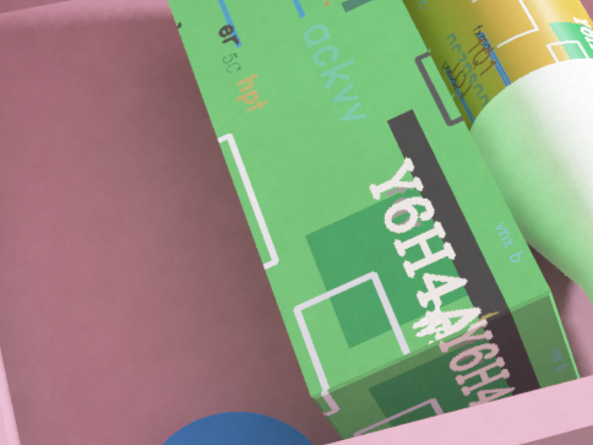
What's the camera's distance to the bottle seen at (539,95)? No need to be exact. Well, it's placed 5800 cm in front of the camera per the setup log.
About 45 cm, going by the photo. Is 5800 cm a typo?
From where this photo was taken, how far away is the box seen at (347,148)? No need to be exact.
40 cm
